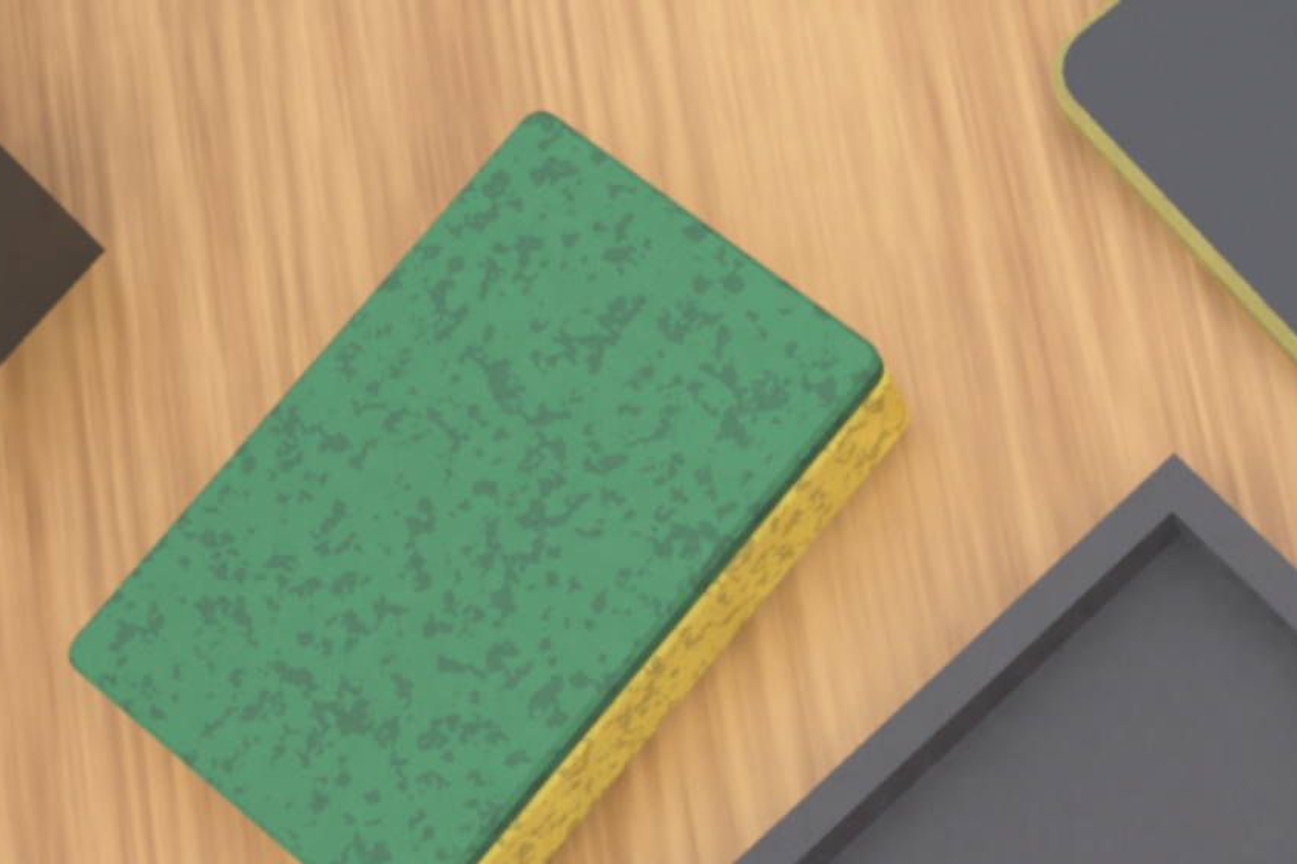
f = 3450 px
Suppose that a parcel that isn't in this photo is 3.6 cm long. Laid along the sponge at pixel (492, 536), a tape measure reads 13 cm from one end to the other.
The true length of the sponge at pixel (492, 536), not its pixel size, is 13 cm.
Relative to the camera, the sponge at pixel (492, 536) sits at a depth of 59.9 cm.
